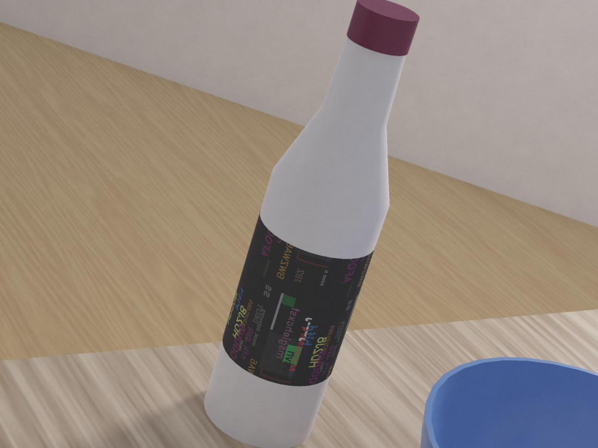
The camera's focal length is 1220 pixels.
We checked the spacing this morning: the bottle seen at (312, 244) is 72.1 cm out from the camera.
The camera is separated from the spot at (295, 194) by 71.6 cm.
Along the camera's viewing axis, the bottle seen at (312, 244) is 72.1 cm out.
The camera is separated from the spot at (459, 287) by 380.8 cm.
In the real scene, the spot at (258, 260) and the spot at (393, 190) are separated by 365.8 cm, point to point.
